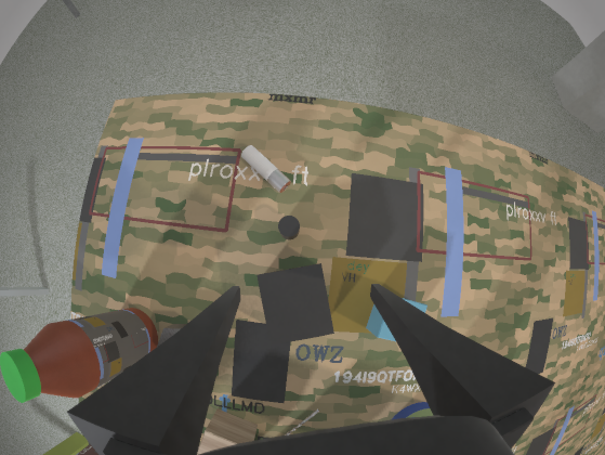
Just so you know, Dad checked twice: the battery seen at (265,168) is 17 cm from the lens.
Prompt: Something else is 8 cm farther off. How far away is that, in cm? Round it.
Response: 25 cm

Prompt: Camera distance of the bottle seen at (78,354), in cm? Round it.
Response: approx. 8 cm

